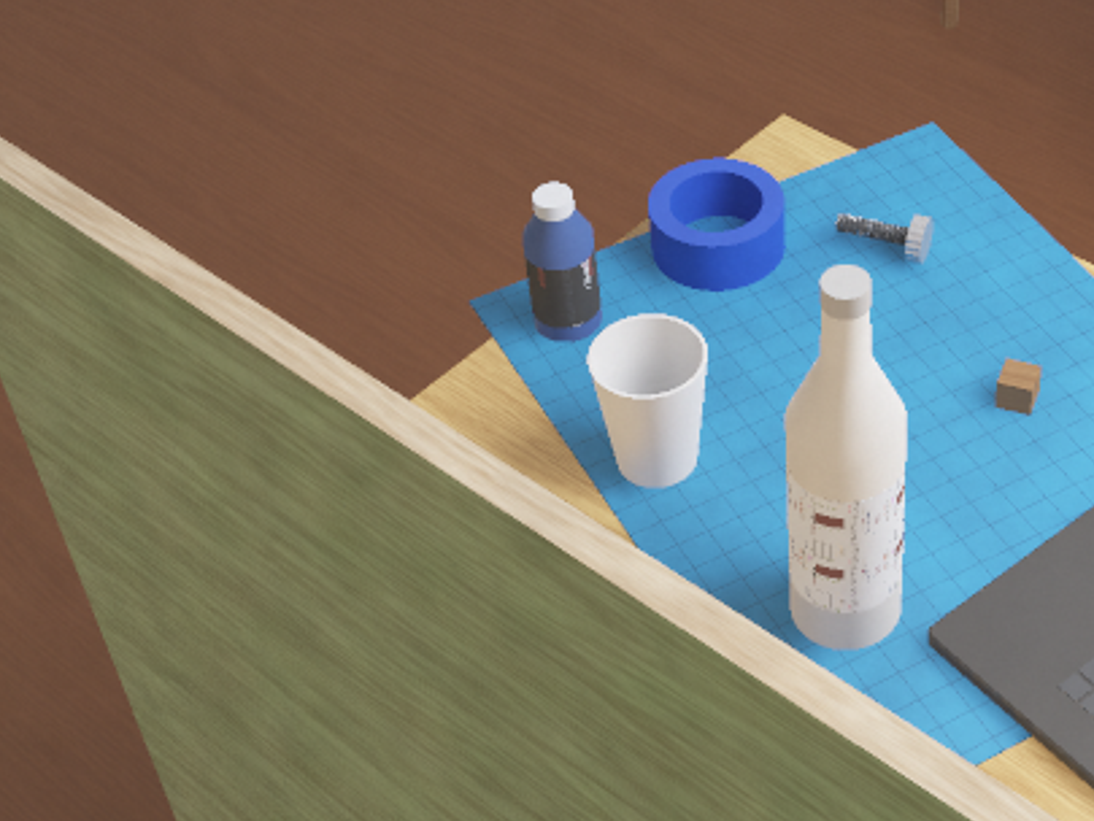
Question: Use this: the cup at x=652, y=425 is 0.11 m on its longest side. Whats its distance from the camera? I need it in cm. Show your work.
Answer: Physical size ~ 11.0 cm (given)
Opposite edges: (648, 314), (648, 484)
Apparent size = 484 - 314 = 170 px
Focal length ~ 2020 px
Depth = focal length * physical size / apparent size = 2020 * 11.0 / 170 = 130.7 cm
